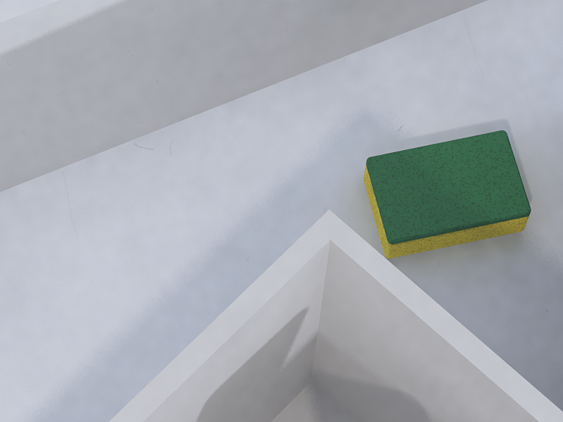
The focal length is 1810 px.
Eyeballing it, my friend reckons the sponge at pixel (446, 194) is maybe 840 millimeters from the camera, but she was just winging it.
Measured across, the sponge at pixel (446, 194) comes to 63 millimeters.
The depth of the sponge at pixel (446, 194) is 1097 millimeters.
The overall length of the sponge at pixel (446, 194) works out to 92 millimeters.
